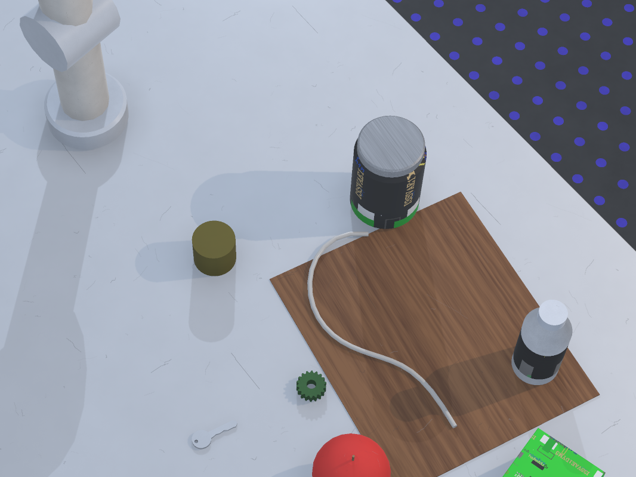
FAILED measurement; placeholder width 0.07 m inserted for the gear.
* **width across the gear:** 0.03 m
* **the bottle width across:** 0.05 m
